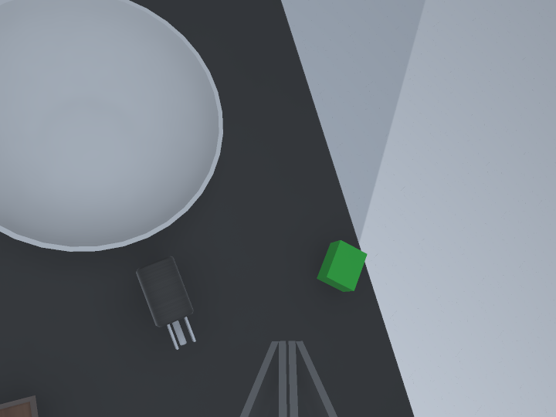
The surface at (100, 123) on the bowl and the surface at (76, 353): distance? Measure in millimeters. approximately 168 mm
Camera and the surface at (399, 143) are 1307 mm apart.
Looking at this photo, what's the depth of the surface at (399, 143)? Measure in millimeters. 1307 mm
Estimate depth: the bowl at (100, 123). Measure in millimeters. approximately 365 mm
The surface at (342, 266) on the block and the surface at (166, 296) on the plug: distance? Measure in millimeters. approximately 144 mm
